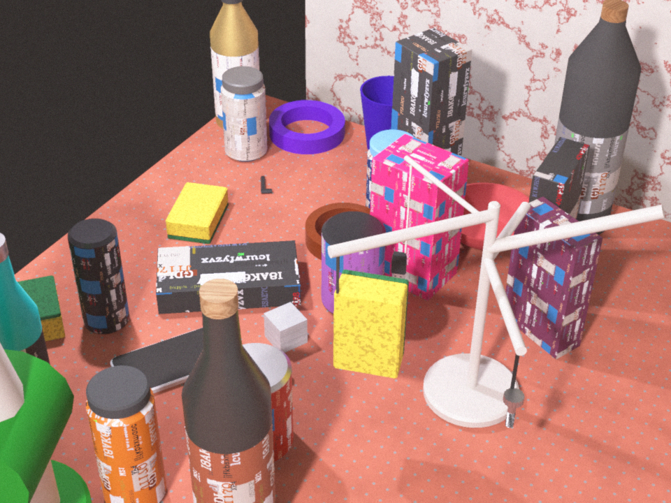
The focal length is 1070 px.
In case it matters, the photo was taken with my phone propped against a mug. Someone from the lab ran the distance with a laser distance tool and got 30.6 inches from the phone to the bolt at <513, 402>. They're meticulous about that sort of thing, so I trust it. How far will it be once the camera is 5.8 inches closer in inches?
24.8 inches

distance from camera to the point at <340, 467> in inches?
~34.8 inches

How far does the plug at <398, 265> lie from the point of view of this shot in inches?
~37.1 inches

